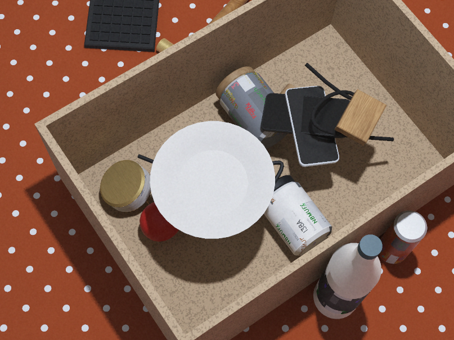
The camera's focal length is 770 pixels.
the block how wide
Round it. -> 5 centimeters
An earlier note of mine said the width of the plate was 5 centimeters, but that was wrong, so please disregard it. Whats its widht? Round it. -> 19 centimeters
